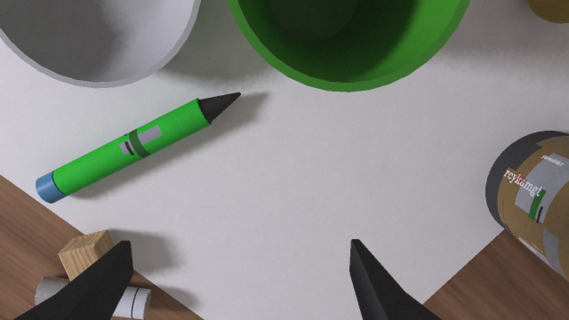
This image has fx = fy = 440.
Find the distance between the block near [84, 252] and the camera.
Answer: 25.1 cm
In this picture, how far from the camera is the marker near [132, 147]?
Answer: 24.2 cm
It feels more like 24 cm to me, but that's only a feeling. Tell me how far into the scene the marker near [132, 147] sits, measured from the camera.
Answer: 24.2 cm
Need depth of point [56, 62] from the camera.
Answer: 22.1 cm
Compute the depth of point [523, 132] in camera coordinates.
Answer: 26.5 cm
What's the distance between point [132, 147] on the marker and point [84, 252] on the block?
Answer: 6.8 cm
